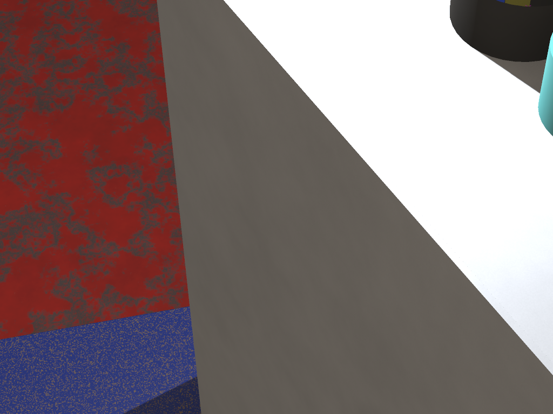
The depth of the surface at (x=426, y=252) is 67 centimeters.
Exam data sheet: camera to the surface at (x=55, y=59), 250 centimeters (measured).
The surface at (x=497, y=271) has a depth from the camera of 64 centimeters.
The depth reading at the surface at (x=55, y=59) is 250 centimeters.
